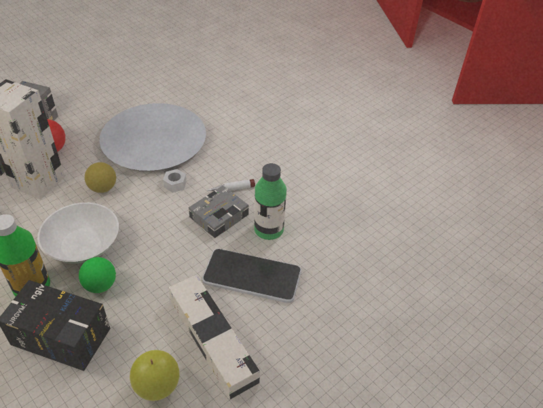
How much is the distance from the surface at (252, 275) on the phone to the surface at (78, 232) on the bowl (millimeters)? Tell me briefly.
It comes to 319 millimetres.

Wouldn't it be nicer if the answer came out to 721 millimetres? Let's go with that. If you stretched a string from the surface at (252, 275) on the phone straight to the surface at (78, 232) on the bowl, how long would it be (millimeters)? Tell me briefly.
Approximately 319 millimetres.

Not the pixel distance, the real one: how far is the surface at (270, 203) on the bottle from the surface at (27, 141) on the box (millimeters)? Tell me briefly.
Just about 428 millimetres.

